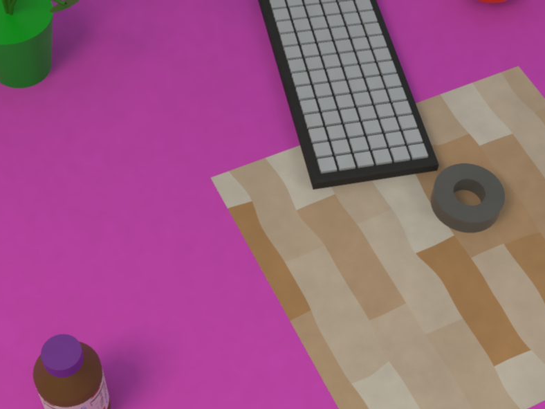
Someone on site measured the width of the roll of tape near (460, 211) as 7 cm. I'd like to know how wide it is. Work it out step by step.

Real size ≈ 7.0 cm (your figure)
There's nothing to calculate: the width is 7.0 cm.
